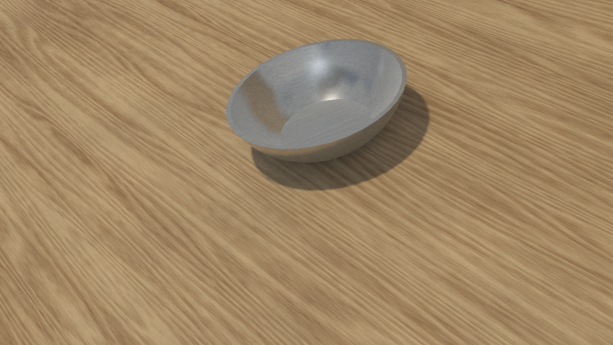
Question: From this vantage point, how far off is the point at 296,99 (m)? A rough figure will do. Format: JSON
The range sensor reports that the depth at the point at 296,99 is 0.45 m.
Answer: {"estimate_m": 0.45}

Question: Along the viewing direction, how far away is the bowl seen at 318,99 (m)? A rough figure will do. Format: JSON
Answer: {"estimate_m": 0.45}

